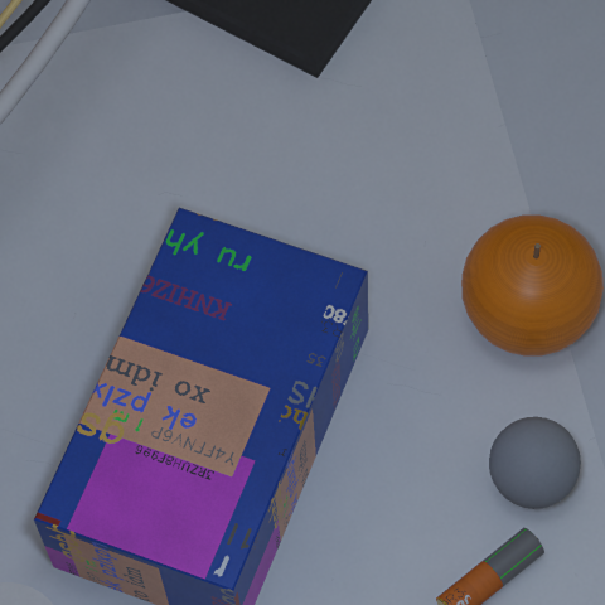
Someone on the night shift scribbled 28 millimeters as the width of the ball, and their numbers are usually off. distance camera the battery about 963 millimeters
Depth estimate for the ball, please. about 958 millimeters
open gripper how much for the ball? about 39 millimeters
